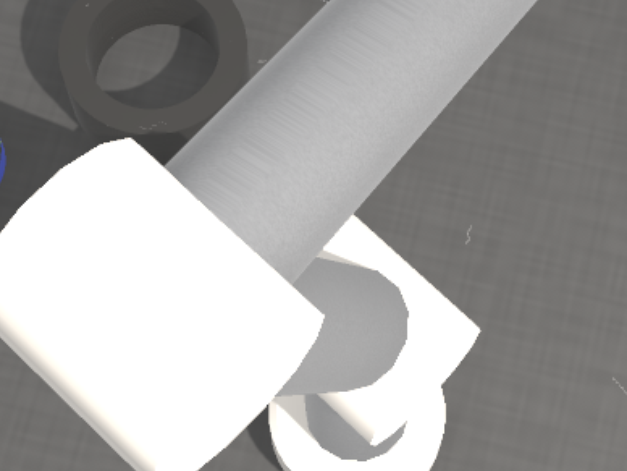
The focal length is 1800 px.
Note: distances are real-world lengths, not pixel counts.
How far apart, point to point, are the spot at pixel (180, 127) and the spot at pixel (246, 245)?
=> 47.5 cm
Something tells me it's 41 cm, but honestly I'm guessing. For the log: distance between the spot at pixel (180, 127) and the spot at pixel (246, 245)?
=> 47.5 cm
